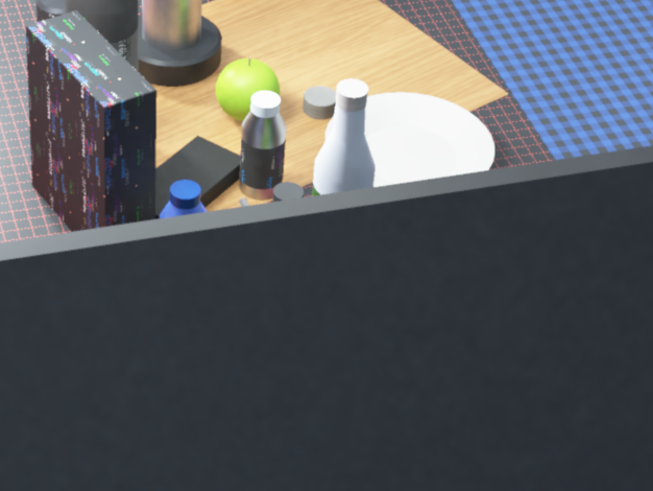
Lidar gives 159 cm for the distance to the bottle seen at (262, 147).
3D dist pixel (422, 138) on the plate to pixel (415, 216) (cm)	53
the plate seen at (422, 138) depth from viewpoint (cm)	171
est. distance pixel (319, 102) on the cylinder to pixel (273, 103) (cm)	14
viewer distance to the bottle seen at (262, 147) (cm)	159
